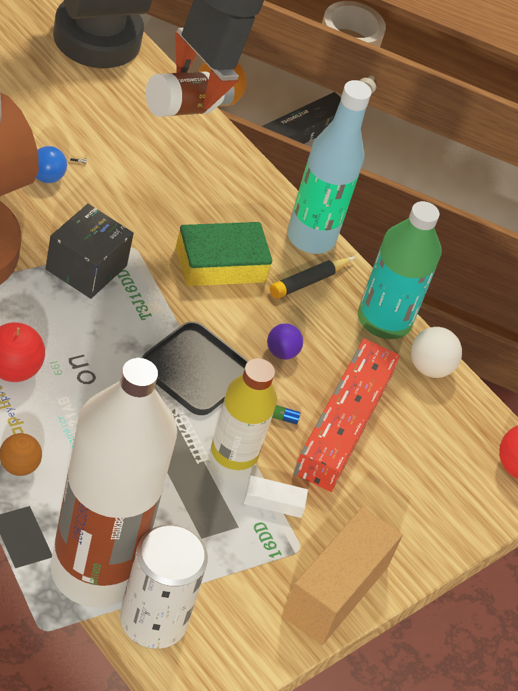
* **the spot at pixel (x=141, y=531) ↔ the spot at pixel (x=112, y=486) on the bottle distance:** 0.09m
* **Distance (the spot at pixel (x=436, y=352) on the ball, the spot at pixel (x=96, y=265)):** 0.38m
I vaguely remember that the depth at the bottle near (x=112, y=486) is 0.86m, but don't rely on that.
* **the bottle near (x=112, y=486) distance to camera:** 1.54m
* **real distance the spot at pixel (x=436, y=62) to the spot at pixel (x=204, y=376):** 1.07m
